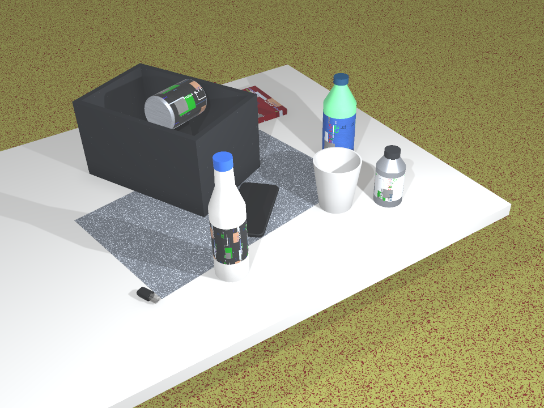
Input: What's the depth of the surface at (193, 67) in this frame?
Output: 3.364 meters
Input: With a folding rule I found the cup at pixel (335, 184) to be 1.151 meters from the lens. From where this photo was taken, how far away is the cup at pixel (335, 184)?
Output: 1.151 meters
